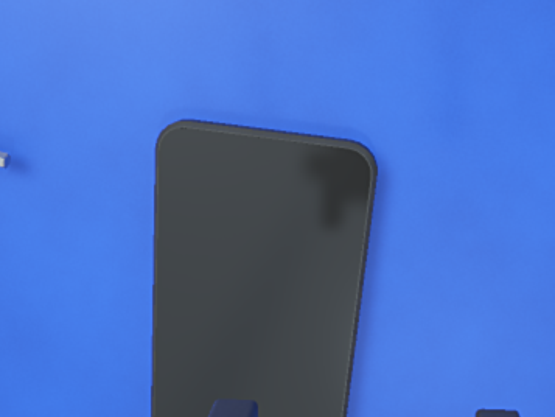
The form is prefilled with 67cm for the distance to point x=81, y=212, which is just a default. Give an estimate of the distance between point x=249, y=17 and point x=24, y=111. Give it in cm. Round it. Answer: 9
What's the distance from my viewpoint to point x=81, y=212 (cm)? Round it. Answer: 26
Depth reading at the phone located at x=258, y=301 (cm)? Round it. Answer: 25
